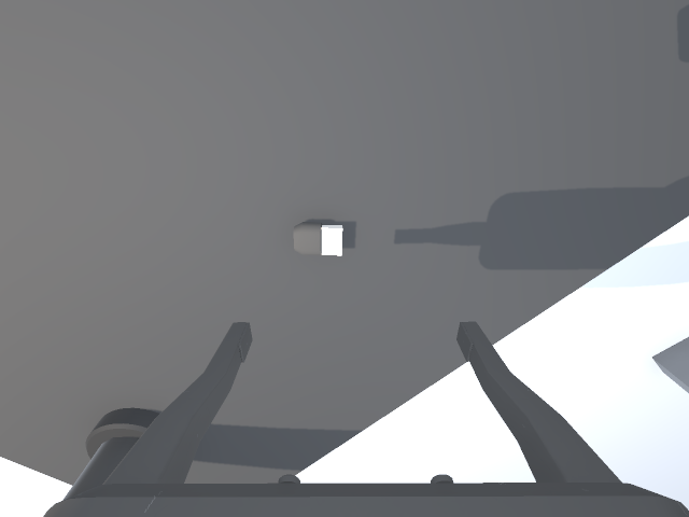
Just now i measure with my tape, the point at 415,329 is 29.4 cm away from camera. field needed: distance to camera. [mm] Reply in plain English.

The point at 415,329 sits 294 millimetres from the camera.

